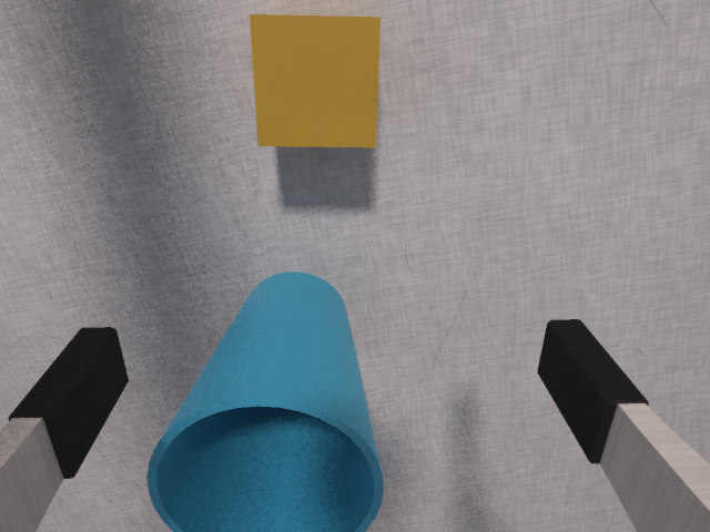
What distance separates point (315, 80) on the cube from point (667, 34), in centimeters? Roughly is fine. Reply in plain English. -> Approximately 15 centimetres.
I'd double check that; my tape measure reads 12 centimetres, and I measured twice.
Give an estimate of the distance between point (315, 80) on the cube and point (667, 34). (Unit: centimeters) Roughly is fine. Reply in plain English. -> I get 12 centimetres.
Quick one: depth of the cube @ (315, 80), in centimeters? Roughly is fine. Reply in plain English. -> 14 centimetres from the camera.
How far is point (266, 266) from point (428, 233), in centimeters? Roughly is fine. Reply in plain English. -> Straight line: 6 centimetres.
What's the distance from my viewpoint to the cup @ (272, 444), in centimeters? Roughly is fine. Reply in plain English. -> That's 18 centimetres.
